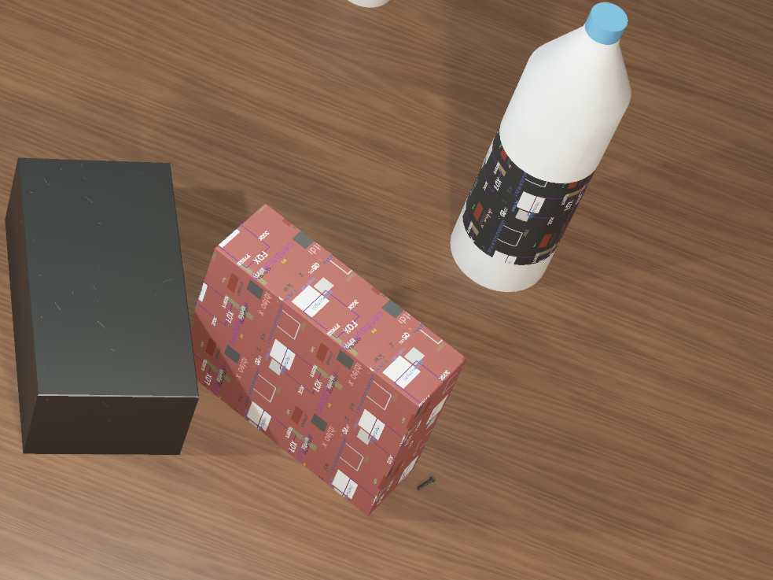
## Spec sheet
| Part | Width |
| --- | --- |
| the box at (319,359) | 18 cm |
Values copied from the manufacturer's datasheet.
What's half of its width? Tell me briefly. It works out to 9 cm.
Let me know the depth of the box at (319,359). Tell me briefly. Depth: 163 cm.
